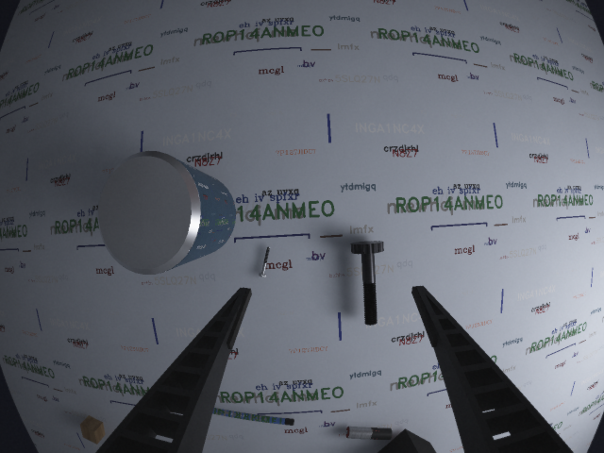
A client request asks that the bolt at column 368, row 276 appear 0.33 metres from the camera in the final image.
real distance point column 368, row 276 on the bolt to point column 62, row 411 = 0.453 metres
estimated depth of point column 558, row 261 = 0.276 metres
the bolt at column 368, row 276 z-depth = 0.252 metres
